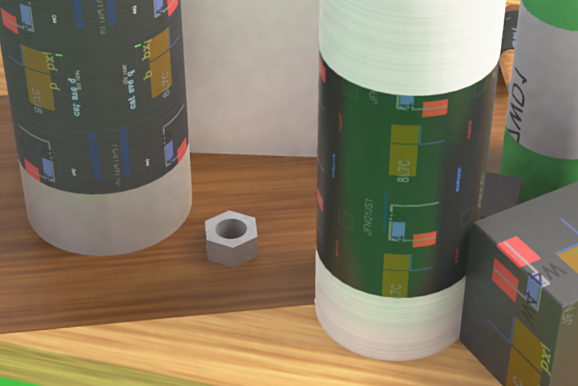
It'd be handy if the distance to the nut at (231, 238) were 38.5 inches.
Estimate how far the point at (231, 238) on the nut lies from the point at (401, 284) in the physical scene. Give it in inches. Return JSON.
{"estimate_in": 5.1}
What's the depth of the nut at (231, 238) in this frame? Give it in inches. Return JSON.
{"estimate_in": 28}
